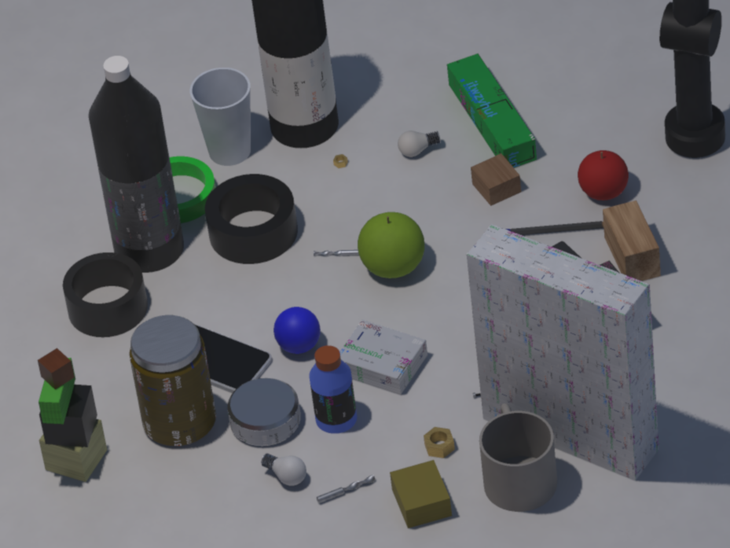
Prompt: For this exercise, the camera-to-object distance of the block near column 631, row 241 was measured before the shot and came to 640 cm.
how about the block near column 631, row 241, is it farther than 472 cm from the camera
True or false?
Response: true

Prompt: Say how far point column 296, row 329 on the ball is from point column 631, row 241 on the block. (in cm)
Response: around 55 cm

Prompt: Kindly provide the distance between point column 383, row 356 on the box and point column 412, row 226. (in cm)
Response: around 24 cm

